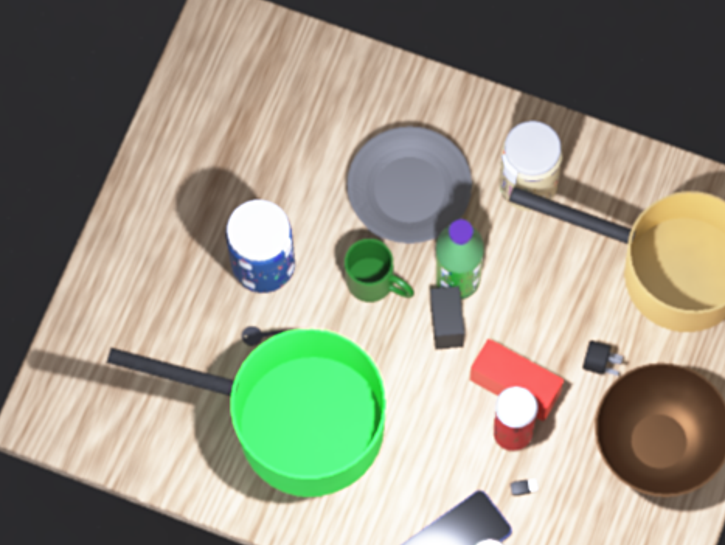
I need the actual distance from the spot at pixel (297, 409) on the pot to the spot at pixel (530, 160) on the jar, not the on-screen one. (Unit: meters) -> 0.45 m
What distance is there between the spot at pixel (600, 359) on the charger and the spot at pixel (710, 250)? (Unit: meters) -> 0.23 m
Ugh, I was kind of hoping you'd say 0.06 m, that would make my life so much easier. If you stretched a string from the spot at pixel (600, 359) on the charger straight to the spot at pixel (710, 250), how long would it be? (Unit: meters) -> 0.23 m
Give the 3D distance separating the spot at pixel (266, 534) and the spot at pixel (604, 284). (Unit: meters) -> 0.57 m
